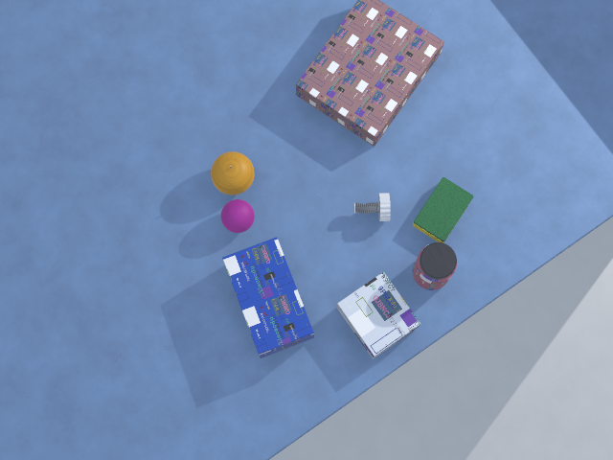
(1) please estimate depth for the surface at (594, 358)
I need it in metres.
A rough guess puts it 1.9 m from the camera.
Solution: About 2.34 m
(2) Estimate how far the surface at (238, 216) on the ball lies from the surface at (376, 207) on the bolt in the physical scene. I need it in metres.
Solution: About 0.23 m
